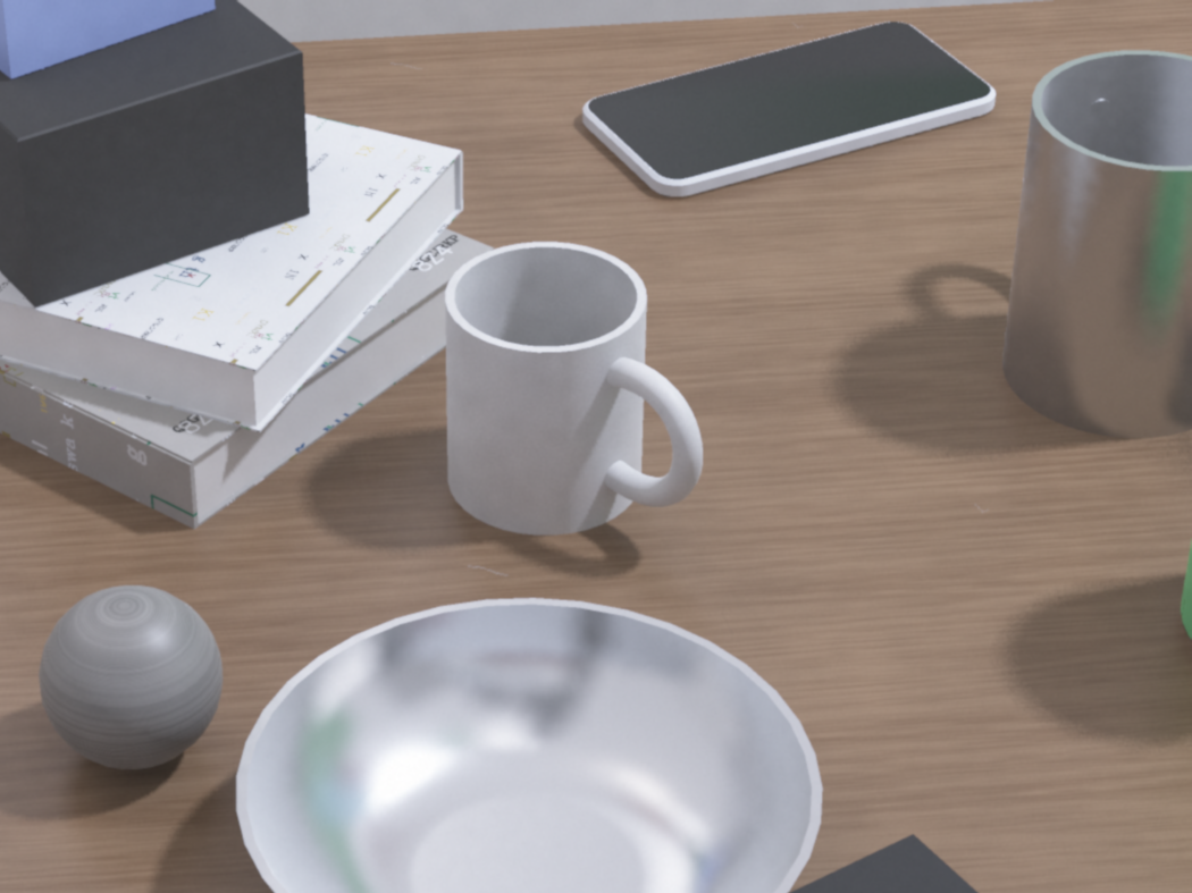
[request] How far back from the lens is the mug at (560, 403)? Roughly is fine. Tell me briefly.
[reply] 40 in, roughly.
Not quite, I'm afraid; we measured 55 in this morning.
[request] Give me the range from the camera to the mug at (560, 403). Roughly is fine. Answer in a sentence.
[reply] It's 55 in, as stated.
